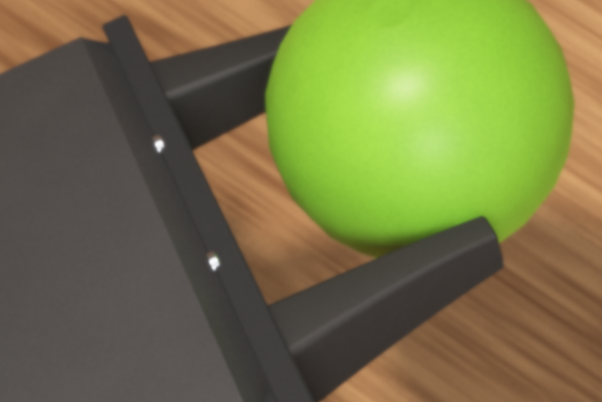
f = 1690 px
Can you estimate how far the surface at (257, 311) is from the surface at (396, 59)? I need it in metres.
0.051
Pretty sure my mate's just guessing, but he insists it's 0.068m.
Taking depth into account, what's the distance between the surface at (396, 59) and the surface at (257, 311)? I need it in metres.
0.051
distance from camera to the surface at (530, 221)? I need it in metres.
0.44
